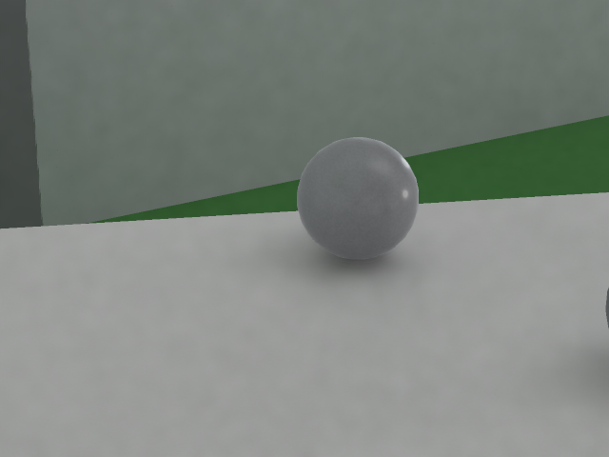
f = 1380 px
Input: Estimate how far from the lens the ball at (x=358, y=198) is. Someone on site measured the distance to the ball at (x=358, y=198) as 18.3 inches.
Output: 18.3 inches
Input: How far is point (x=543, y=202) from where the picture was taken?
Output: 21.3 inches
